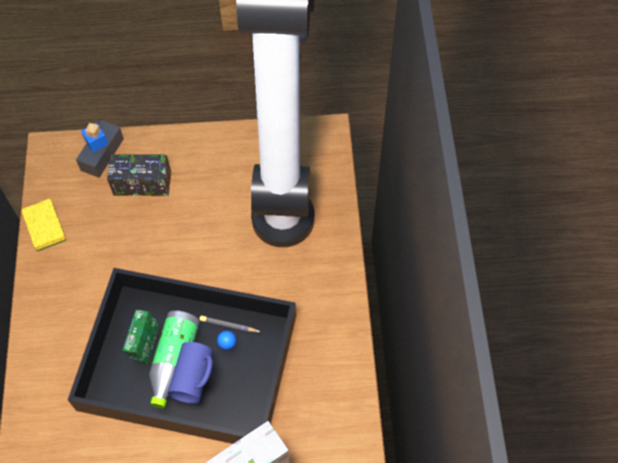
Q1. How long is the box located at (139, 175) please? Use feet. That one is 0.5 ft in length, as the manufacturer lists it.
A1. It's 0.5 ft long.

